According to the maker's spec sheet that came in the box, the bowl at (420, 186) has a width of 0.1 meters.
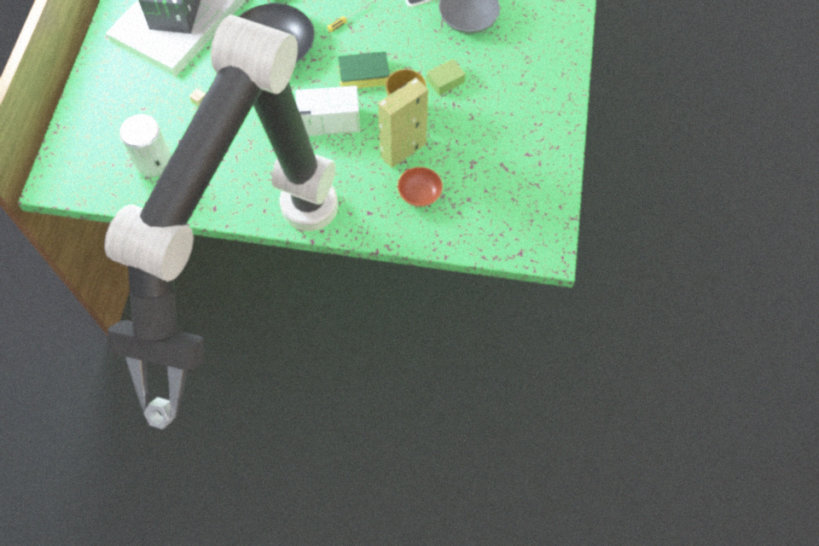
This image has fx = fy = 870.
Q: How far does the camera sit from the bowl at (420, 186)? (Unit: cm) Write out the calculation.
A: Real size ≈ 10.0 cm (your figure)
Opposite edges: (401, 195), (439, 176)
Size in pixels = √((439 - 401)² + (195 - 176)²) = 42 px
Depth = focal length × real size / size in pixels = 870 × 10.0 / 42 = 207.1 cm
